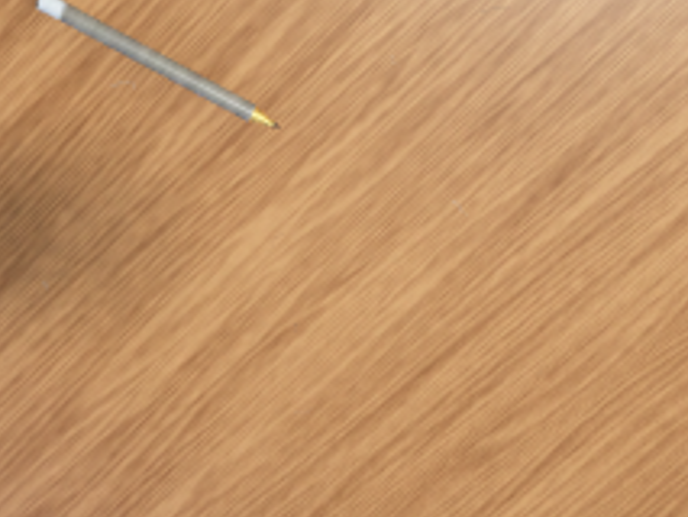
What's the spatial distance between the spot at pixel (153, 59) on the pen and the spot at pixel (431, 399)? 7.3 inches
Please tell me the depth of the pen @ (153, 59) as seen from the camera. 16.7 inches
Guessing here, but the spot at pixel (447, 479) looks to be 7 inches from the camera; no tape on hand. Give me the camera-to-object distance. 20.1 inches
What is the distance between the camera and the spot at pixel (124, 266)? 18.3 inches
